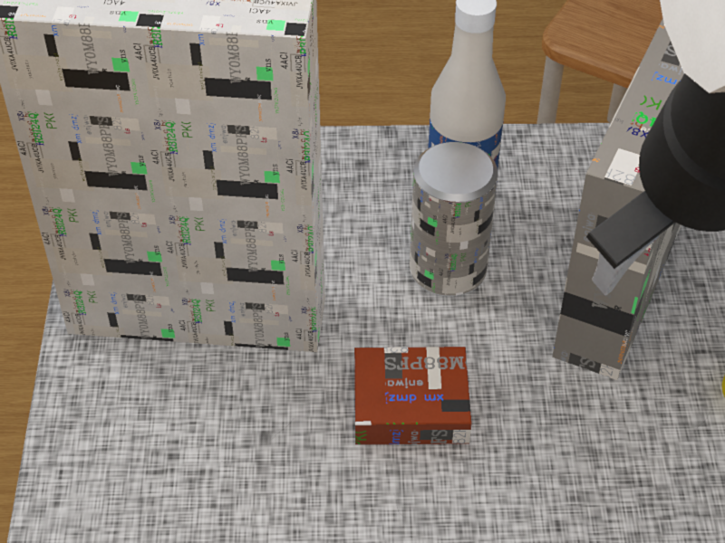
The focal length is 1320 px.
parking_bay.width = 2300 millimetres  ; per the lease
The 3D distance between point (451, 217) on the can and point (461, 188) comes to 25 millimetres.
